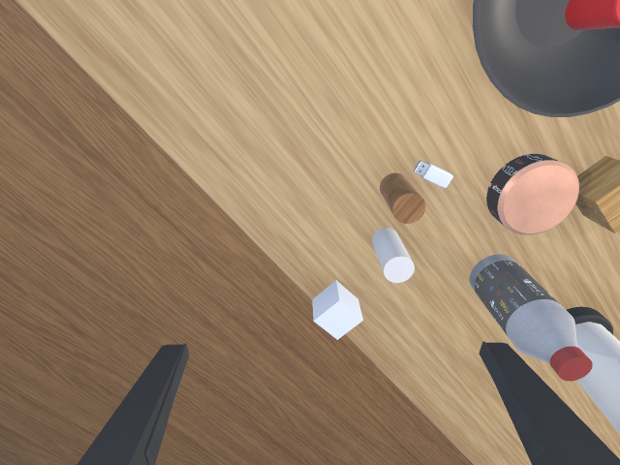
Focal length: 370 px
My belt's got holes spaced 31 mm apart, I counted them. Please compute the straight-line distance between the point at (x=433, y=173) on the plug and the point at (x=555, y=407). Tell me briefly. ~335 mm
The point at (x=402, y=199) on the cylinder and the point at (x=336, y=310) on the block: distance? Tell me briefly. 160 mm or so.
